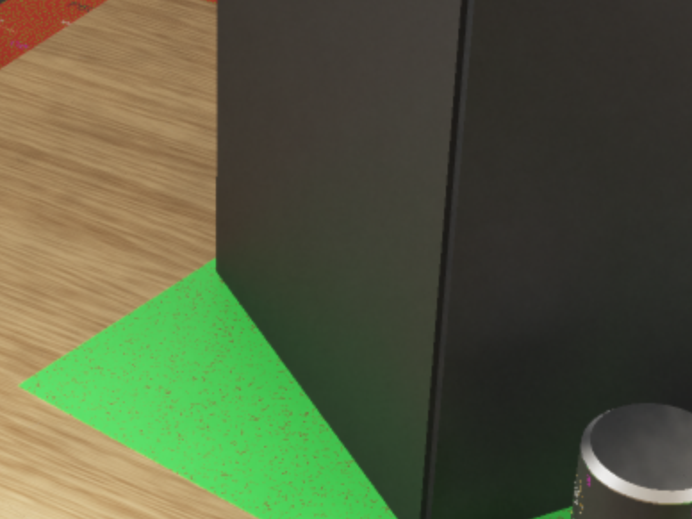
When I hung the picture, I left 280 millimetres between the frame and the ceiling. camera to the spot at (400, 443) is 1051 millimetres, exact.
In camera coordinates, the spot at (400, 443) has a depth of 1051 millimetres.
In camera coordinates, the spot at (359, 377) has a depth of 1085 millimetres.
